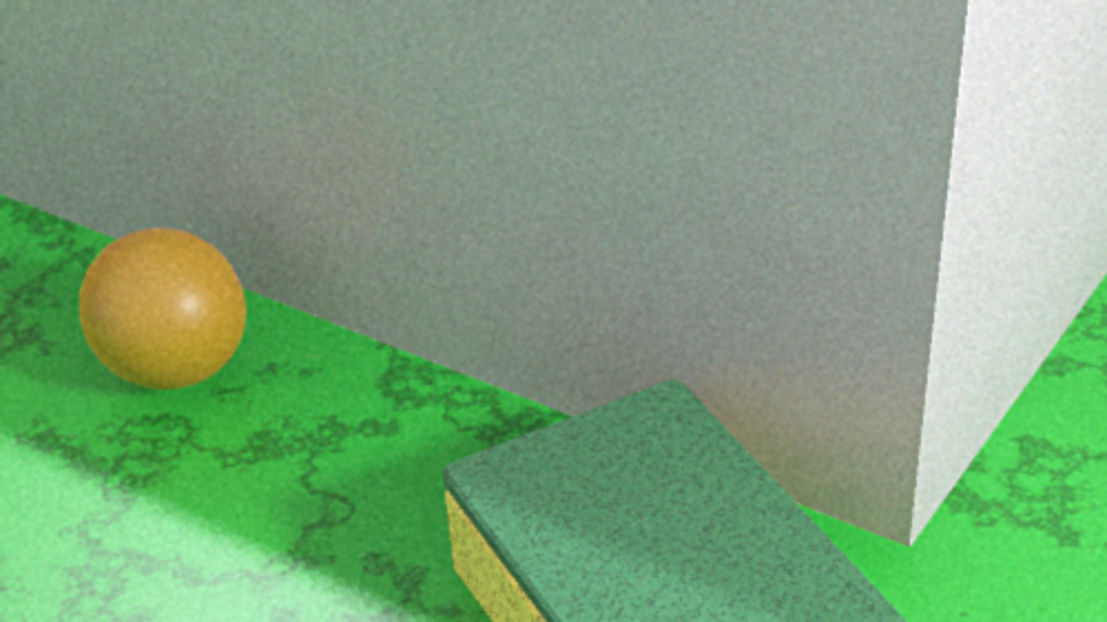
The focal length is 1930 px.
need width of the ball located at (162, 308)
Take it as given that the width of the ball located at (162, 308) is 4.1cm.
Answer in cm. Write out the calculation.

Real size ≈ 4.1 cm (as stated)
There's nothing to calculate: the width is 4.1 cm.
